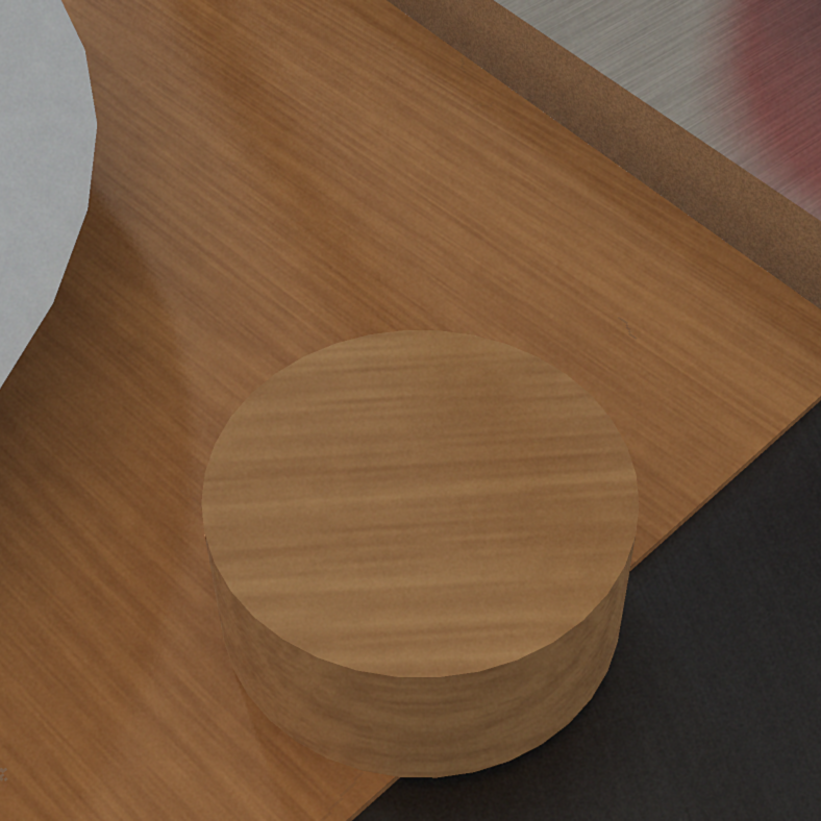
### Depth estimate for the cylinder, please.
17.5 cm

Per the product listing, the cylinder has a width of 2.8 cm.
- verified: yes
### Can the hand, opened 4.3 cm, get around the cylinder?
Yes

